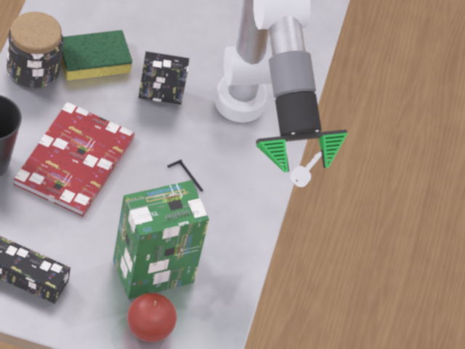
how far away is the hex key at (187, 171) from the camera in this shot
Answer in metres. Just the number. 2.51
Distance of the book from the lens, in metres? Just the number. 2.47
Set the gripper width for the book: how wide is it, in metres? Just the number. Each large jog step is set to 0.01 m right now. 0.12
